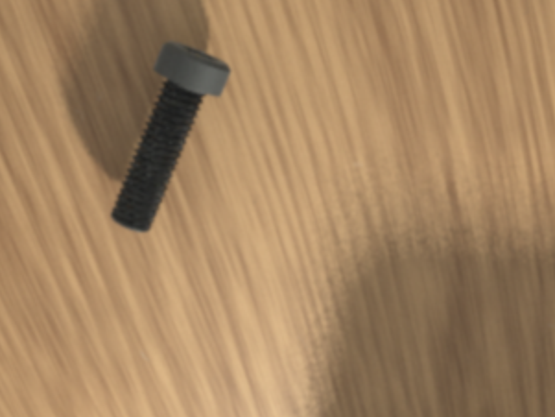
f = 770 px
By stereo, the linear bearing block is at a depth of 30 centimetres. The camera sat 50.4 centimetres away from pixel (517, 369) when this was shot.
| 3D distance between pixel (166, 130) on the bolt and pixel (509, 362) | 27.9 centimetres |
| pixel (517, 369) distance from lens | 50.4 centimetres |
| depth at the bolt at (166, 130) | 39.5 centimetres |
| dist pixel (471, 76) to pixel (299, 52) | 10.1 centimetres |
